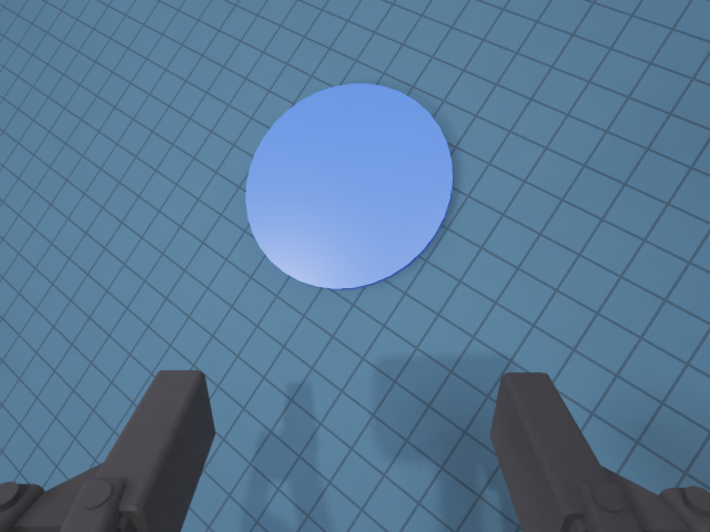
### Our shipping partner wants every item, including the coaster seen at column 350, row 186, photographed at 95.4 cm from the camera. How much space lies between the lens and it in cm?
21.1

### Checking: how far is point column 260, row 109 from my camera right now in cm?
23.7

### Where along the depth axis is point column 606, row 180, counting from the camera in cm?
18.5

